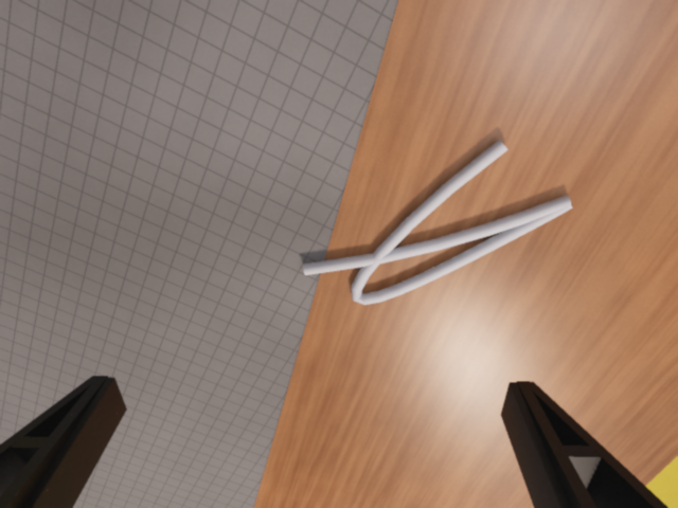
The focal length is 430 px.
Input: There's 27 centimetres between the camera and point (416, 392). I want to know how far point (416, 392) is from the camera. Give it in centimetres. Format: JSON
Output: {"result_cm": 27}
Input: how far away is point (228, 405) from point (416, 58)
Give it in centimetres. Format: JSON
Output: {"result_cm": 23.8}
